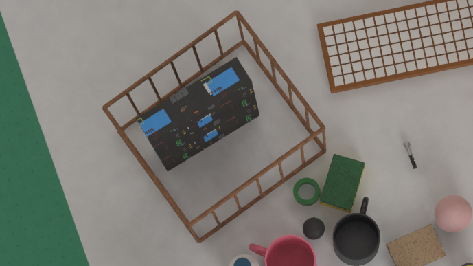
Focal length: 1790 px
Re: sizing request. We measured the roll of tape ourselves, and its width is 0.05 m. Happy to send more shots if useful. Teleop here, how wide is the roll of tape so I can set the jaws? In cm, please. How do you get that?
Actual size ≈ 5.0 cm (from the question)
Answer: 5.0 cm
